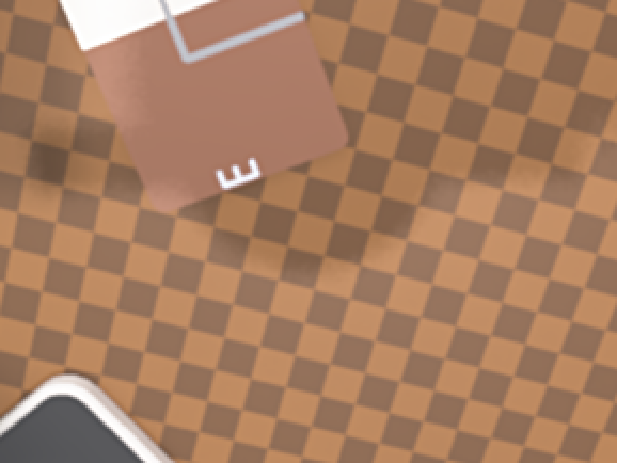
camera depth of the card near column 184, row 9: 218 mm
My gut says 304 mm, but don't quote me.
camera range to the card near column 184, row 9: 218 mm
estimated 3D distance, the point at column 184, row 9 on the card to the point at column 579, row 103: 102 mm
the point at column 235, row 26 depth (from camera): 218 mm
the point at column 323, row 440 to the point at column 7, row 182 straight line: 111 mm
